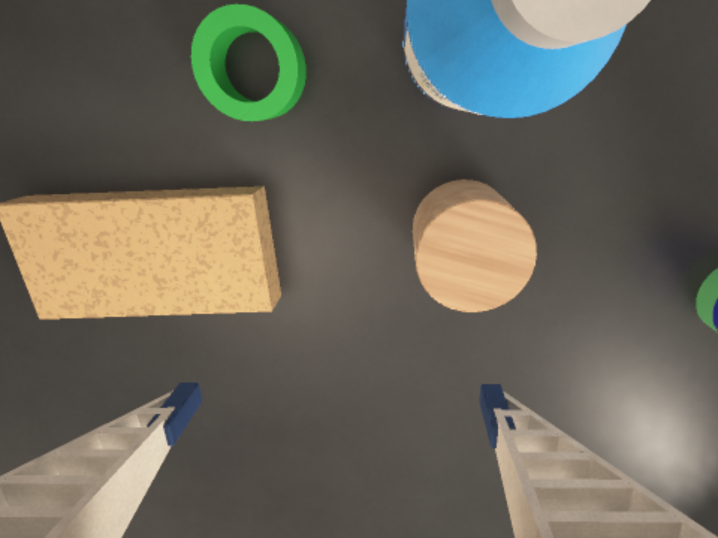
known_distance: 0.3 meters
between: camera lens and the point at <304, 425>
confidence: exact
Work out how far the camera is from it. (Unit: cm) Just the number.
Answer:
30
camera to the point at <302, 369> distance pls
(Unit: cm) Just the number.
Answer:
28.3
